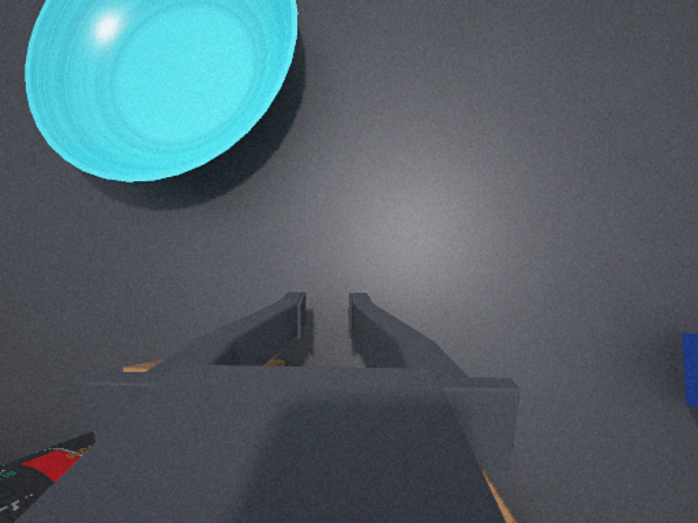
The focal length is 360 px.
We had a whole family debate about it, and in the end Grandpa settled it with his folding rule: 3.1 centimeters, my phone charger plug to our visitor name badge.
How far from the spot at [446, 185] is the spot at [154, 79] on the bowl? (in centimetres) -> It's about 19.8 centimeters.
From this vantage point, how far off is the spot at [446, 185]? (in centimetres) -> That's 19.8 centimeters.
